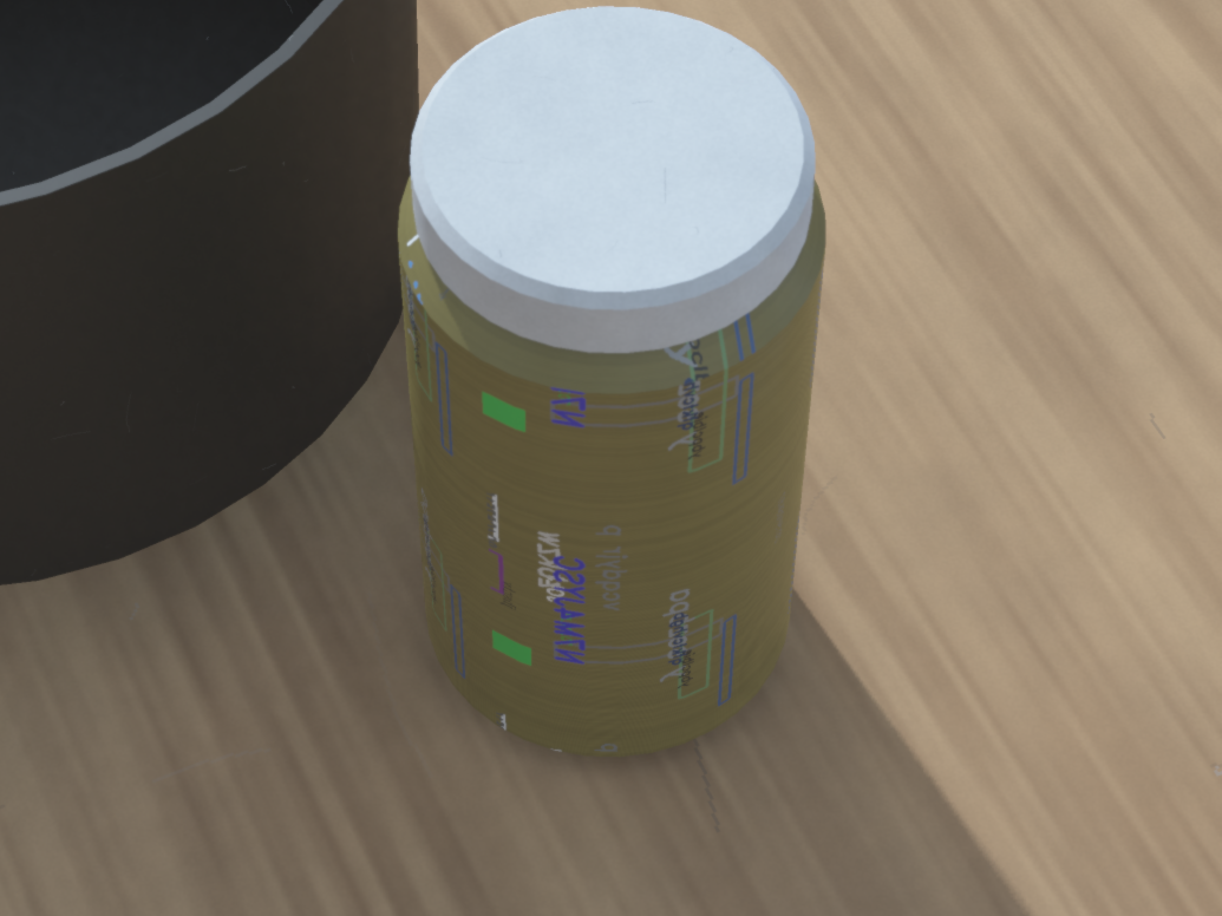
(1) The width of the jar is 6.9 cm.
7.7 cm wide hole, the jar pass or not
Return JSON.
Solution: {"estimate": true}
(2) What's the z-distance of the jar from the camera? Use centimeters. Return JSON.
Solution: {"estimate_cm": 50.4}
